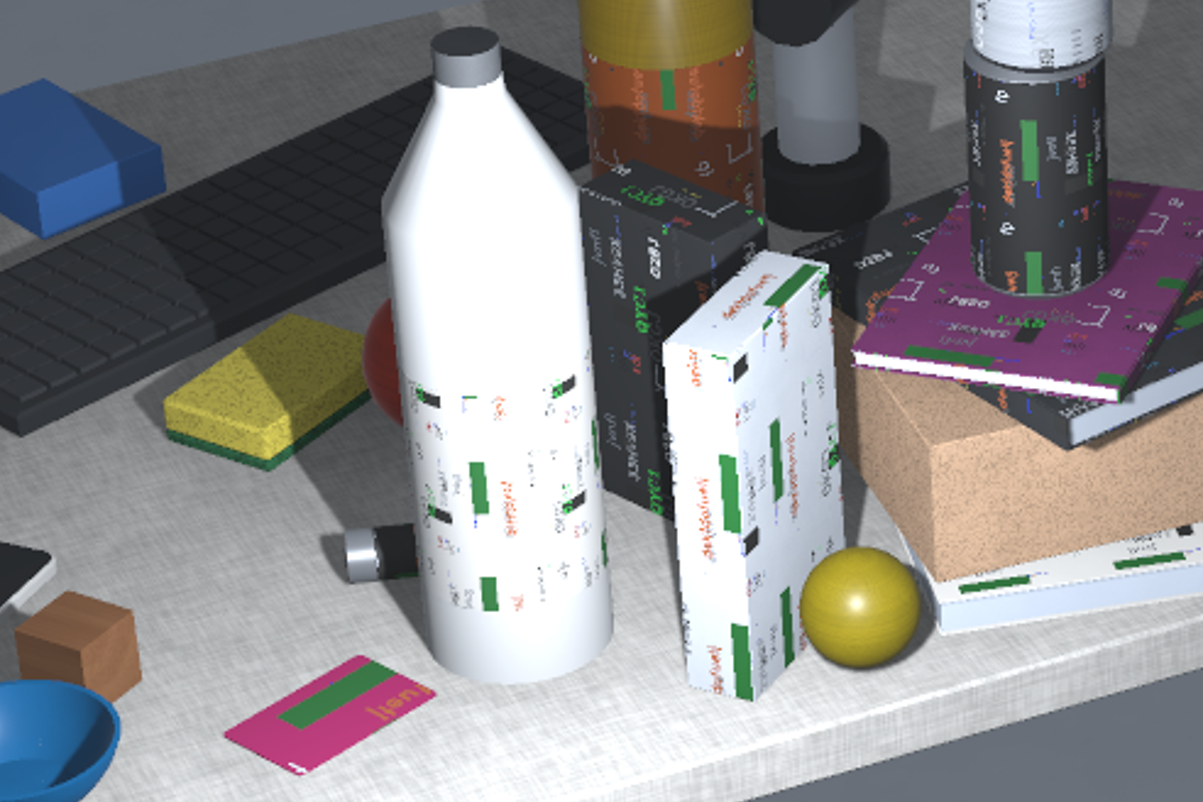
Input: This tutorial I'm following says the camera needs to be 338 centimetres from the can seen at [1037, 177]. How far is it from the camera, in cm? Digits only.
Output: 251
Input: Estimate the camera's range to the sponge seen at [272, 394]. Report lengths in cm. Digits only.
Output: 267
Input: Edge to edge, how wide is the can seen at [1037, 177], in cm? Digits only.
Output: 6
